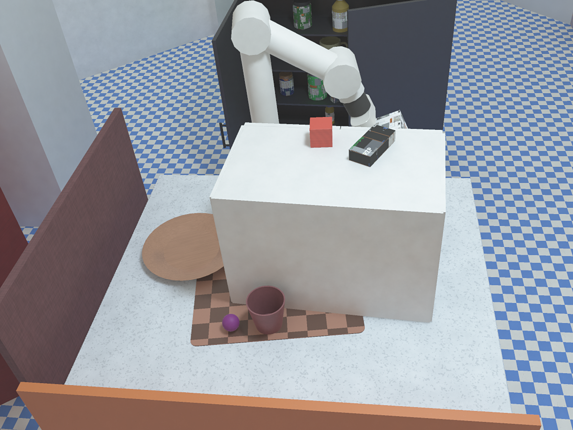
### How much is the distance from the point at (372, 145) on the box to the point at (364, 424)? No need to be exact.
22 inches.

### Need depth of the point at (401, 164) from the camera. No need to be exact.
50 inches.

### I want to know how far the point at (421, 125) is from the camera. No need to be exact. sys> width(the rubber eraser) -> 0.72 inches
101 inches.

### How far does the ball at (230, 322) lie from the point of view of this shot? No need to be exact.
53 inches.

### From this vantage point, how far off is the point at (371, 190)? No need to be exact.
48 inches.

